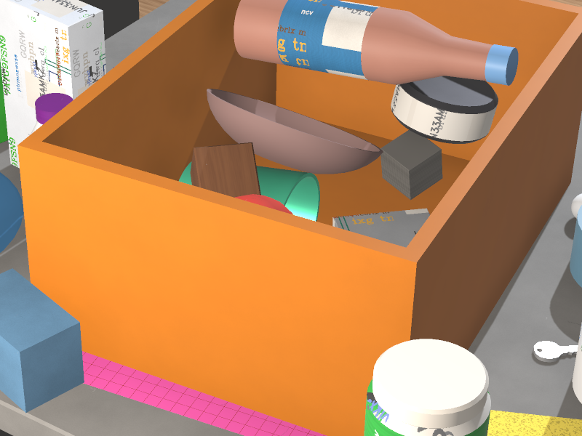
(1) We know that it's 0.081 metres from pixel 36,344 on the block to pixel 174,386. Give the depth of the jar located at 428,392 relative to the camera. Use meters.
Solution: Approximately 0.649 metres
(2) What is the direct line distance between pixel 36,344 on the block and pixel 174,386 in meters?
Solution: 0.081 metres
